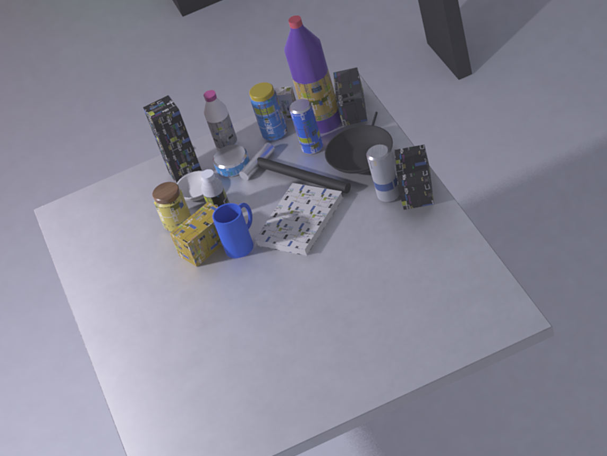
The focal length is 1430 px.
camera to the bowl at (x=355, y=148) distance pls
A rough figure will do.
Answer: About 3.4 m
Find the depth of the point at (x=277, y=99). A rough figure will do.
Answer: About 3.4 m
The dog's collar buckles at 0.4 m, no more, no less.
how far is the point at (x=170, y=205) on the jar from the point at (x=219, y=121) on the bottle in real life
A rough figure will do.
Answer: About 0.3 m
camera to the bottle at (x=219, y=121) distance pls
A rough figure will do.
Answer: About 3.4 m
